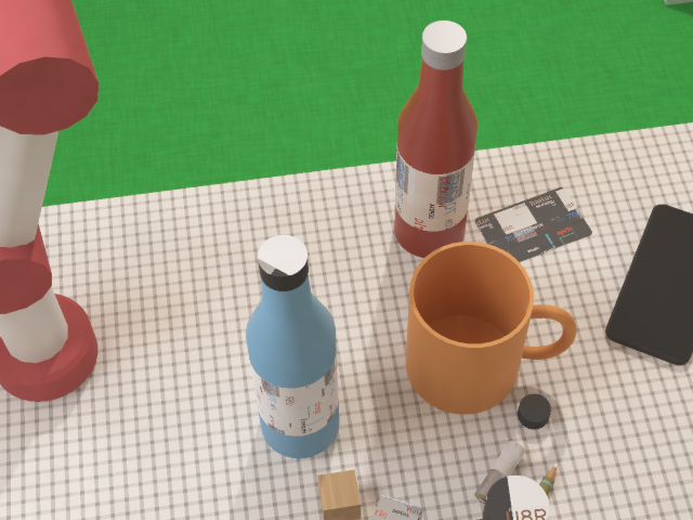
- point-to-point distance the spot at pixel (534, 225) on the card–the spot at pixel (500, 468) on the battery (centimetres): 23
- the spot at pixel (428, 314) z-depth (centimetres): 94.6
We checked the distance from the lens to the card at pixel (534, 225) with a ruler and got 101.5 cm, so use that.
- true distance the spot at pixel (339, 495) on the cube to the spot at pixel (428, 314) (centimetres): 16.7
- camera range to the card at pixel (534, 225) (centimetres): 101.5
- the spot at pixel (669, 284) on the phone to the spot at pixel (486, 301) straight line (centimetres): 15.7
